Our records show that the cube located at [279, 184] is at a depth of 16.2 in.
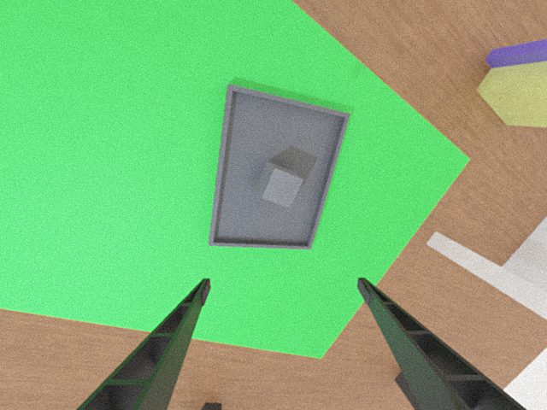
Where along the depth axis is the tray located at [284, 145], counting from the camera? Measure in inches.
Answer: Approx. 17.6 in.
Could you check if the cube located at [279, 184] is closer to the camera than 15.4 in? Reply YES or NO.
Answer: NO.
